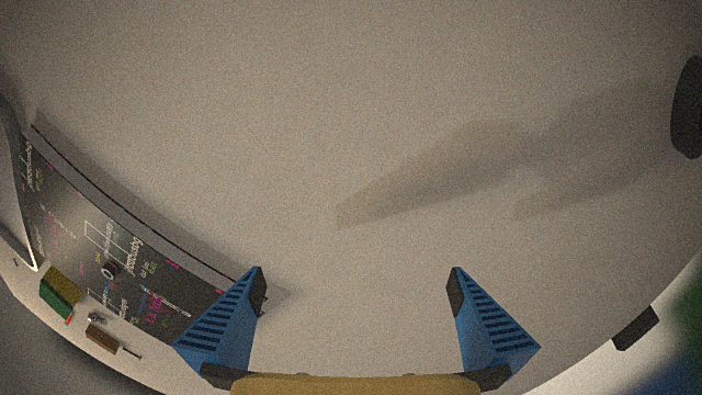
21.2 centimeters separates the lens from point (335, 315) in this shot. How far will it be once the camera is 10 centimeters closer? Going by the figure you gave, it's 11.2 centimeters.
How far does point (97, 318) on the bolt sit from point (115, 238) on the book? Straight line: 24 centimeters.
